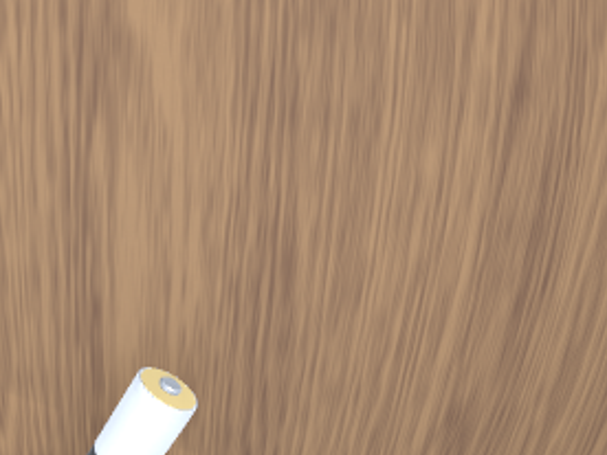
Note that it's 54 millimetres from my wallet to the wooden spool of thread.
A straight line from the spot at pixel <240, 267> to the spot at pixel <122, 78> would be 44 millimetres long.
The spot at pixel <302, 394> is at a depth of 123 millimetres.
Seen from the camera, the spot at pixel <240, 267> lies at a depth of 113 millimetres.
